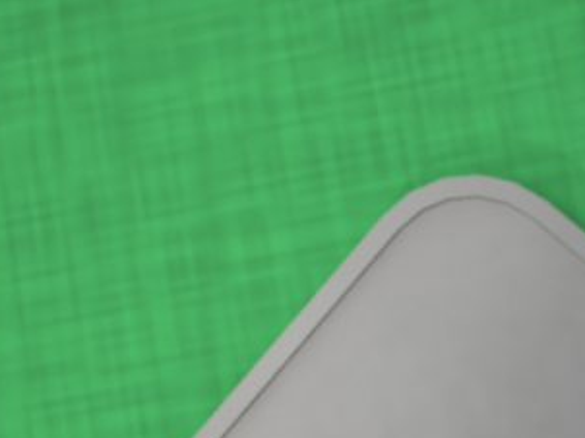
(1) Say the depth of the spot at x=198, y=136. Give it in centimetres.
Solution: 34.2 cm
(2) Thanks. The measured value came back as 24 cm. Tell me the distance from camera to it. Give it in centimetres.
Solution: 24 cm
